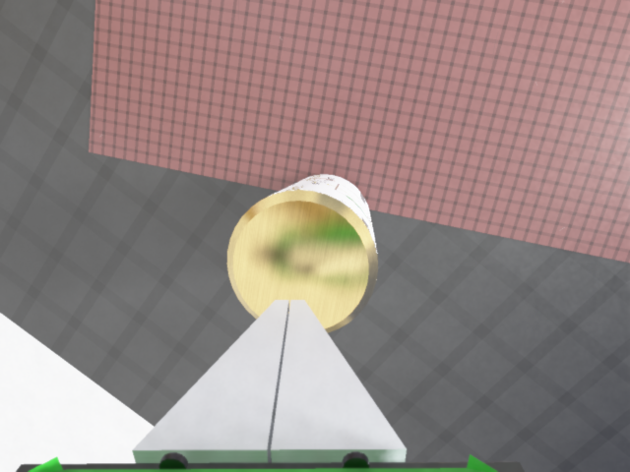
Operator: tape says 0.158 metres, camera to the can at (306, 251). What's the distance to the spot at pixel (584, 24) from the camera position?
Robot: 0.234 metres.
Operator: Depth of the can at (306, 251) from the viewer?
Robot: 0.158 metres.
